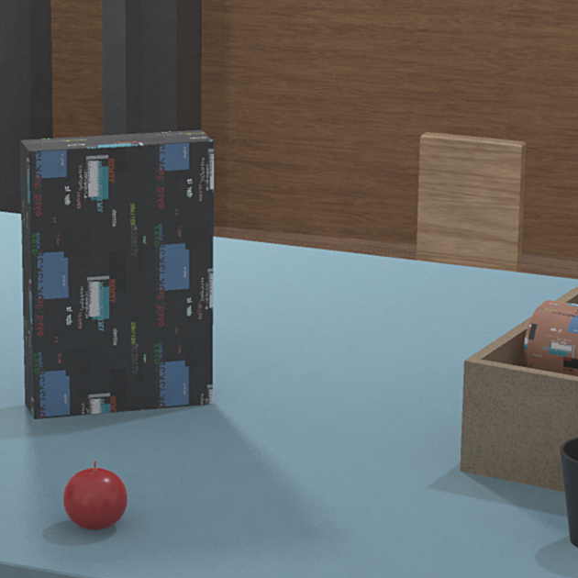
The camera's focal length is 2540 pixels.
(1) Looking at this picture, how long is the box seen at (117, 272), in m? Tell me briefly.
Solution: 0.31 meters end to end.
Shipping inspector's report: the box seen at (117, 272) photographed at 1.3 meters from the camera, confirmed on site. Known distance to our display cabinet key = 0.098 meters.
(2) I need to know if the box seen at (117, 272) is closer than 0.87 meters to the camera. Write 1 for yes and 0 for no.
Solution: 0
